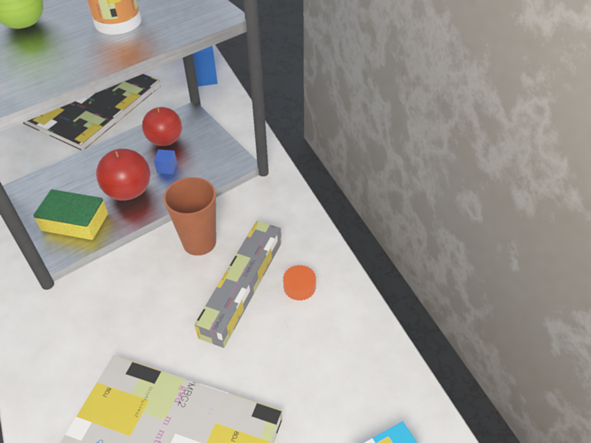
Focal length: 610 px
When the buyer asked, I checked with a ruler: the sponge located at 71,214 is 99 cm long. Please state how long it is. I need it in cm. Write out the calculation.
99 cm can't be right, so I'll go by the picture.
Depth: about 93.8 cm
Edges: (37, 208), (104, 220)
Apparent span = sqrt((104 - 37)^2 + (220 - 208)^2) = 68 px
True span = depth * apparent span / focal length = 93.8 * 68 / 610 = 10.5 cm
